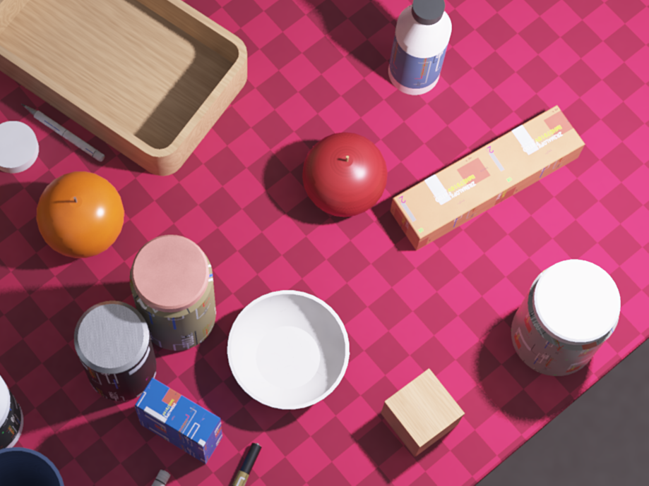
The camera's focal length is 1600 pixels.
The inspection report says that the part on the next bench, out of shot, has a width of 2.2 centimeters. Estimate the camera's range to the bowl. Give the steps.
Actual size ≈ 11.2 cm
Edge pixels: (228, 349), (348, 349)
Apparent size = 348 - 228 = 120 px
Distance = focal length · actual size / apparent size = 1600 · 11.2 / 120 = 149.3 cm
